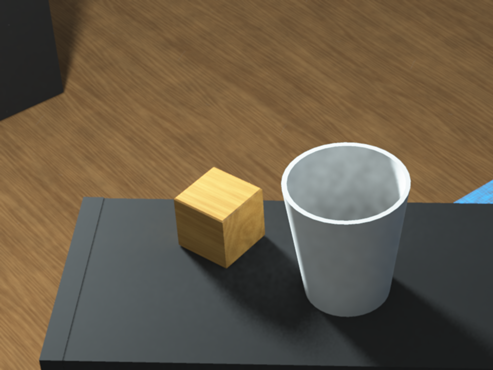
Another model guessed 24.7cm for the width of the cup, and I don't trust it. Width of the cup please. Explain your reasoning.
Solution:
Distance ~ 88.5 cm
Edge pixels: (288, 217), (399, 239)
Apparent size = sqrt((399 - 288)**2 + (239 - 217)**2) = 113 px
Focal length ~ 1460 px
Real size = distance * apparent size / focal length = 88.5 * 113 / 1460 = 6.8 cm
